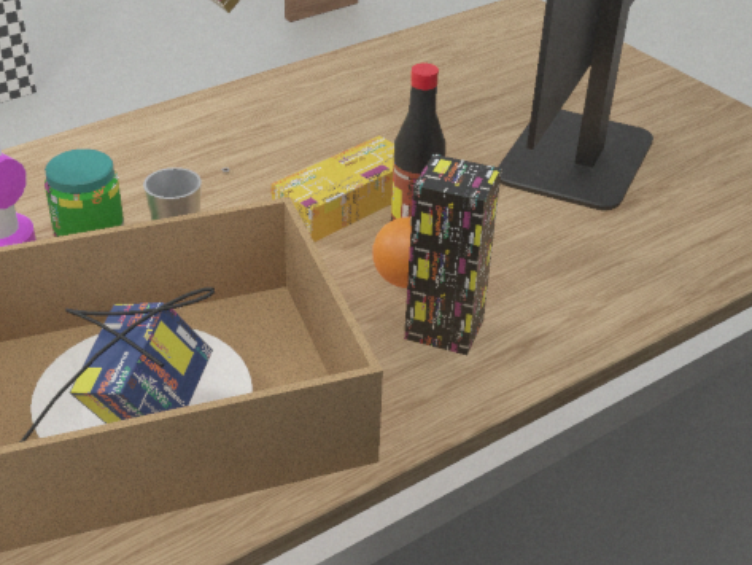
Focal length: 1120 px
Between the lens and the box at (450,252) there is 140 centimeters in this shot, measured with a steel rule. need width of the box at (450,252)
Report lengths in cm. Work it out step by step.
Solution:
Distance from the camera = 140.0 cm (your figure)
Edge pixels: (411, 249), (490, 259)
Size in the image = √((490 - 411)² + (259 - 249)²) = 80 px
Actual size = distance from the camera · size in the image / focal length = 140.0 · 80 / 1120 = 10.0 cm
